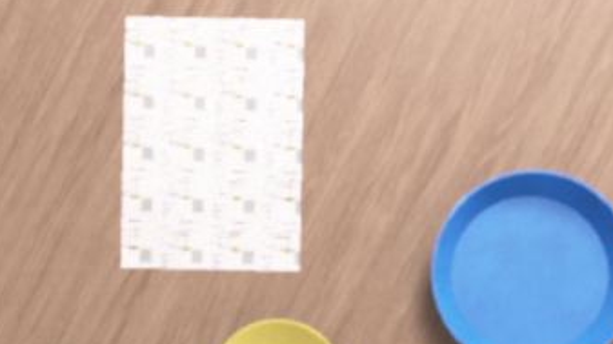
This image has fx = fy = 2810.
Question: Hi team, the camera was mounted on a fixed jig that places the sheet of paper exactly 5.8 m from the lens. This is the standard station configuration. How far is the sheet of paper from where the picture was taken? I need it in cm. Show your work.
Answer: Distance from the camera ≈ 580.0 cm (from the question)
There's nothing to calculate: the depth is 580.0 cm.
